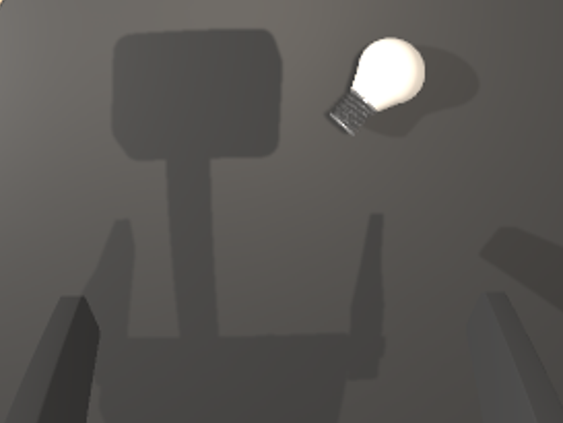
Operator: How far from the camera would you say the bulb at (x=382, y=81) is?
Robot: 18.6 cm
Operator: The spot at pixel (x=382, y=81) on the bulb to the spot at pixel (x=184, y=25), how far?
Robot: 8.3 cm
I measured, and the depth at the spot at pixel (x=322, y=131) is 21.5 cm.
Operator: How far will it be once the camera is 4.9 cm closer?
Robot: 16.6 cm
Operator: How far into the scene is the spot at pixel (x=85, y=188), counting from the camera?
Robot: 21.4 cm
